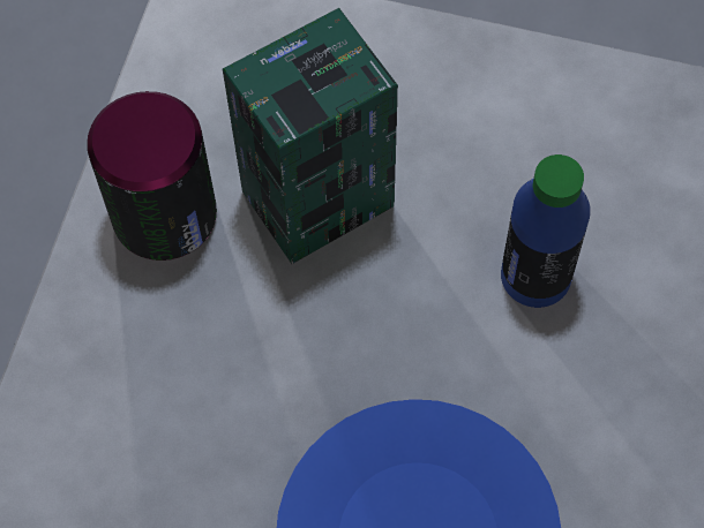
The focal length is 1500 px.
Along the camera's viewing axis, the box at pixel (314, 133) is 904 millimeters out.
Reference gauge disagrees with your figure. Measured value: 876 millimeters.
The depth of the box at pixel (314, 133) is 876 millimeters.
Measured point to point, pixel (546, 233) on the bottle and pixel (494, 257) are 111 millimeters apart.
